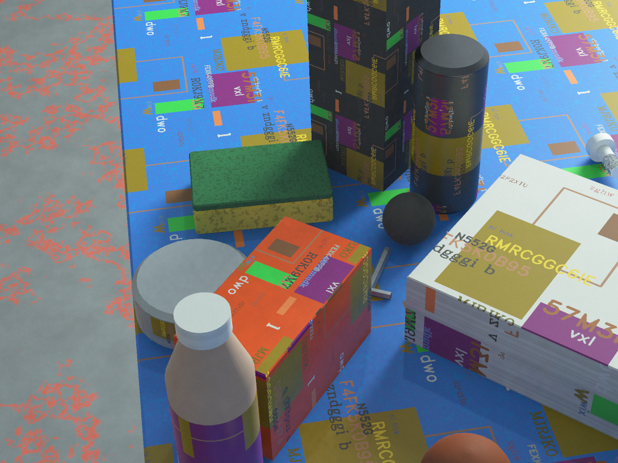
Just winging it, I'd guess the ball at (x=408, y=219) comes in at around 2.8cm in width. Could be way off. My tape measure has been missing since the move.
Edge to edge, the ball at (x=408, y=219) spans 3.9cm.
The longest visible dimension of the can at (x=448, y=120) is 13.9cm.
